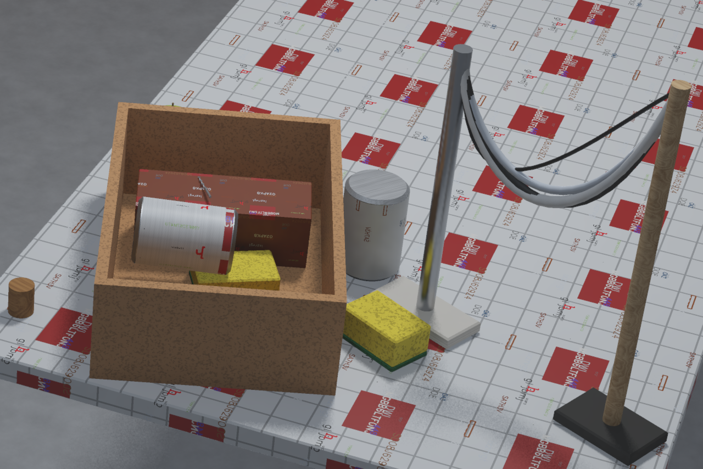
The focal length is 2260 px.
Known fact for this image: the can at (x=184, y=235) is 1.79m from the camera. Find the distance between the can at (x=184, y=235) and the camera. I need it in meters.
The stated value is 1.79m.

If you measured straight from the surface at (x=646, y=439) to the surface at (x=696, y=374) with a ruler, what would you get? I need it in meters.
Straight line: 0.12m.

